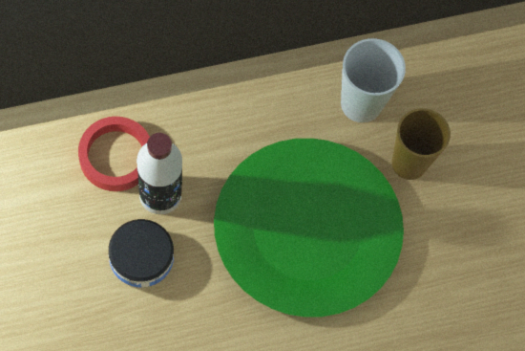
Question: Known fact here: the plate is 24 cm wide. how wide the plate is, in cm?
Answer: 24 cm

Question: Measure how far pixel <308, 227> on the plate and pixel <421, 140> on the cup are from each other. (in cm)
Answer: 18 cm

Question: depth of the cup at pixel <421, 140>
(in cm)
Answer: 163 cm

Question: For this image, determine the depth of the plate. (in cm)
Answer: 162 cm

